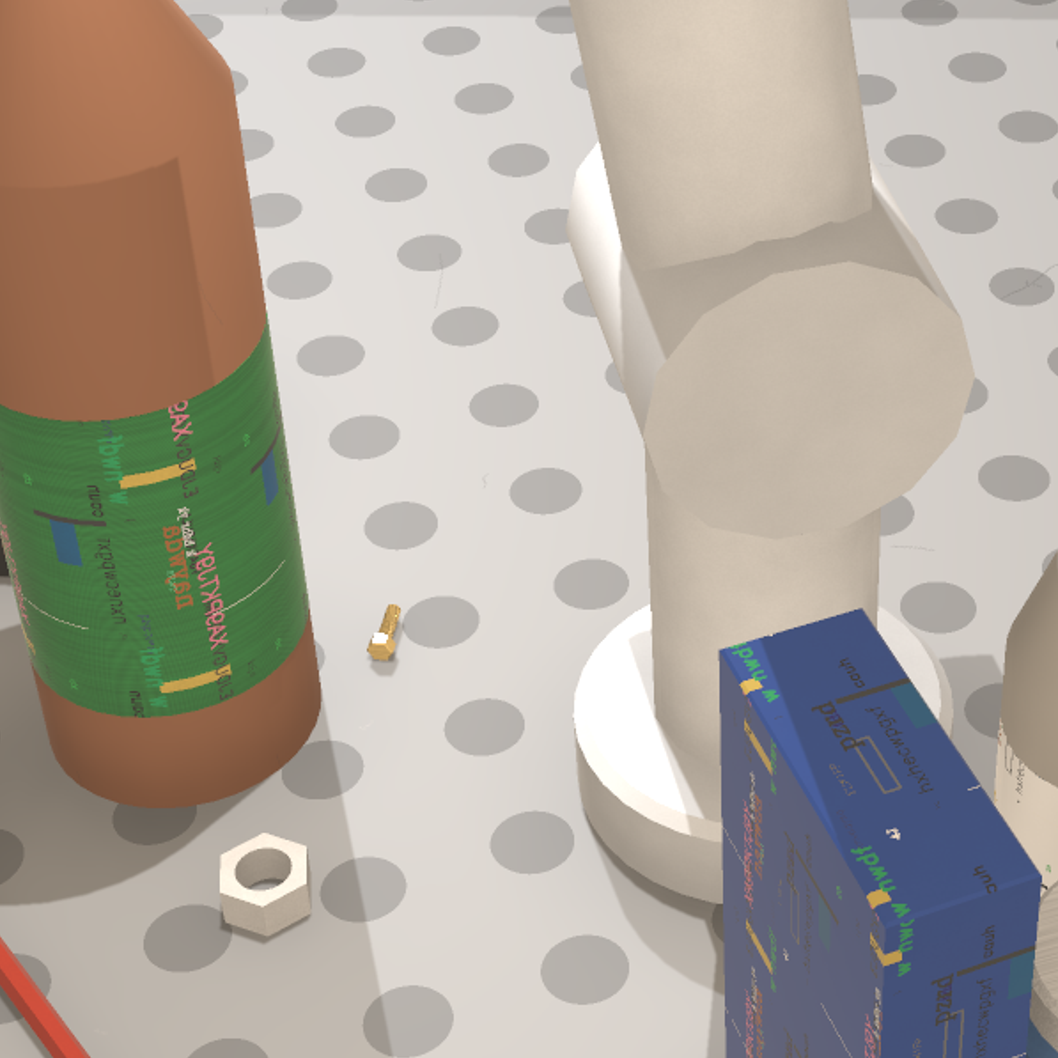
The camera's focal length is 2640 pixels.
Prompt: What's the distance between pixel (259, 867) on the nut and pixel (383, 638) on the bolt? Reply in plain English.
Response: My estimate is 4 inches.

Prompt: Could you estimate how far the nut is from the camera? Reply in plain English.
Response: It's roughly 31.5 inches from the lens.

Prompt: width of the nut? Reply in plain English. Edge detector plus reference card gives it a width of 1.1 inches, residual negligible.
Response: 1.1 inches

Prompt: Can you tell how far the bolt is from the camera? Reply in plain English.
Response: The depth is 35.9 inches.

